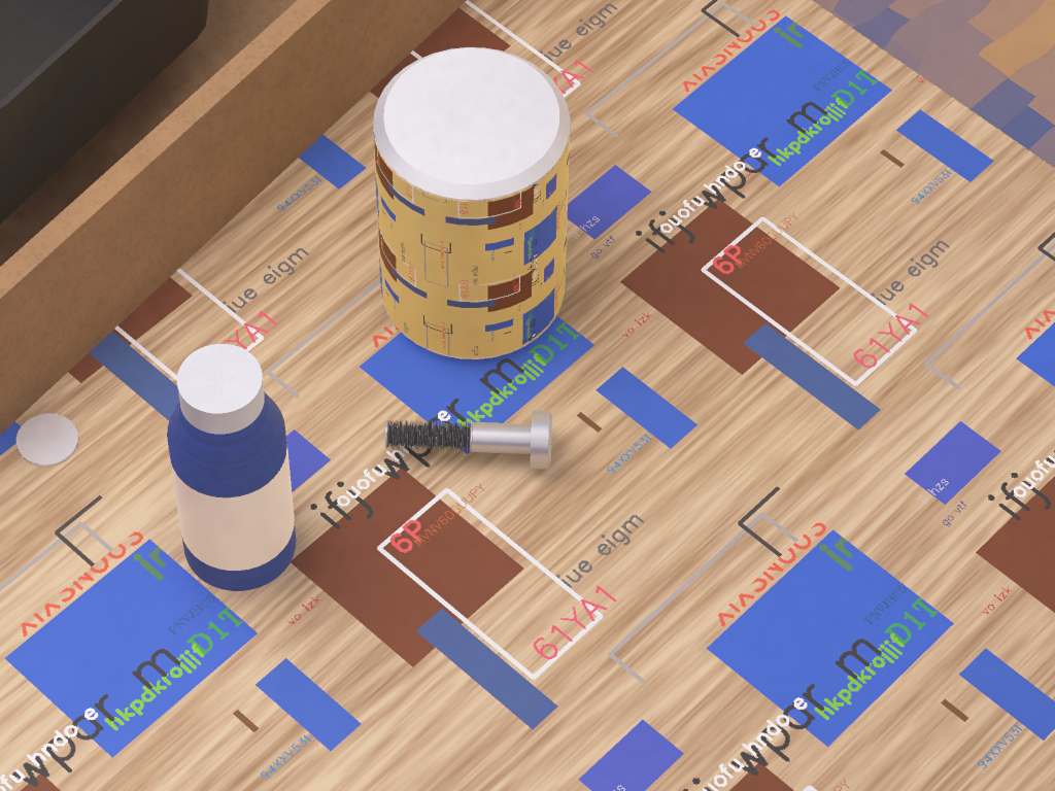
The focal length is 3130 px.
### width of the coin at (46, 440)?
Around 24 mm.

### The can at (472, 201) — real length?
Around 126 mm.

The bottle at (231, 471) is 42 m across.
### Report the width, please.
It looks closer to 42 mm, so I'd double-check that 42 m.

